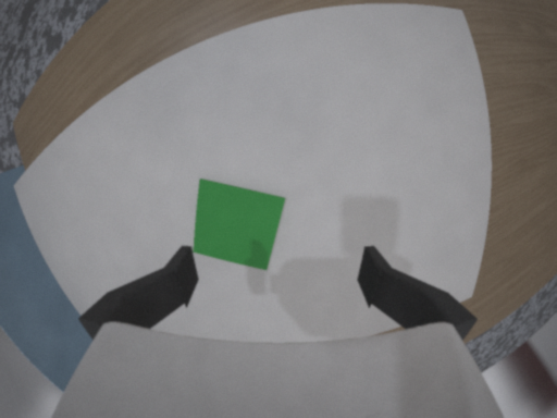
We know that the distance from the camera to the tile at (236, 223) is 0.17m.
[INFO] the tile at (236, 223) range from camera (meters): 0.17
